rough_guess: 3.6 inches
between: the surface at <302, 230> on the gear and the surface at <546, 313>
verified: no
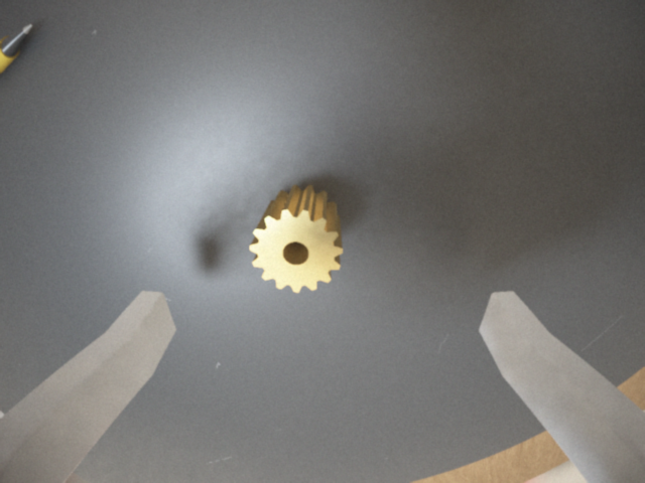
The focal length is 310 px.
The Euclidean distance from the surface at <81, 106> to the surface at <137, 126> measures 1.1 inches.
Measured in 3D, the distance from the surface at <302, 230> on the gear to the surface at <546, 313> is 4.9 inches.
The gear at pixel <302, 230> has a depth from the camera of 3 inches.
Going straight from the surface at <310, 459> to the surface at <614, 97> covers 10.2 inches.
